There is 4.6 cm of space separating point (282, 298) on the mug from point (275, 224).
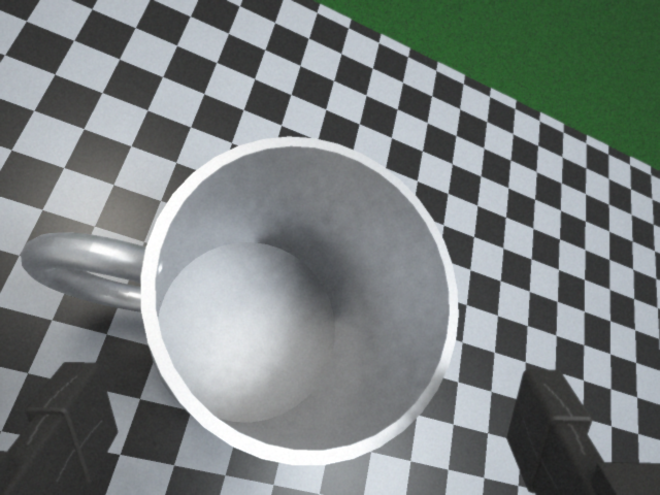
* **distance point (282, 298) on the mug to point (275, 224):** 4.6 cm
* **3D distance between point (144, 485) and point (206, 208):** 13.2 cm
